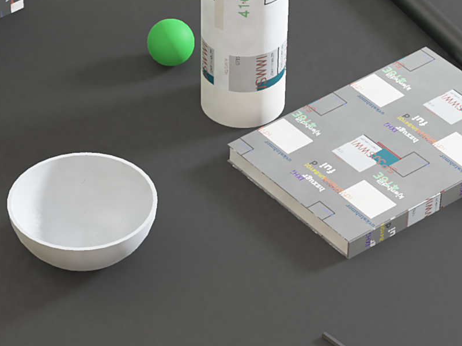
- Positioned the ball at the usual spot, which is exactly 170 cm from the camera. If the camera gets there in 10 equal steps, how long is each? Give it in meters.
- 0.17 m
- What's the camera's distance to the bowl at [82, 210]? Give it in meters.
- 1.56 m
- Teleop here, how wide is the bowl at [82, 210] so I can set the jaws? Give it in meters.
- 0.12 m
